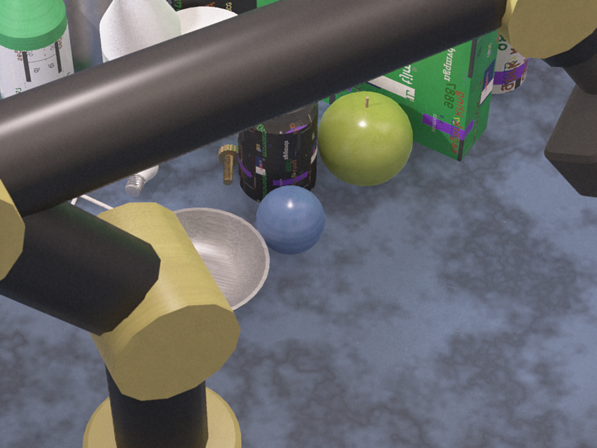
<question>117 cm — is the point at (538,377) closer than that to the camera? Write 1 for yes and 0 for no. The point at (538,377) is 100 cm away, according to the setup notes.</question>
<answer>1</answer>
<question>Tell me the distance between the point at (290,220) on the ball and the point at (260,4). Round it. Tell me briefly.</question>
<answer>Straight line: 19 cm.</answer>
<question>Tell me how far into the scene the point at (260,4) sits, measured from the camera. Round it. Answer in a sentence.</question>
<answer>The depth is 113 cm.</answer>
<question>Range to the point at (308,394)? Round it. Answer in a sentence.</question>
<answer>That's 99 cm.</answer>
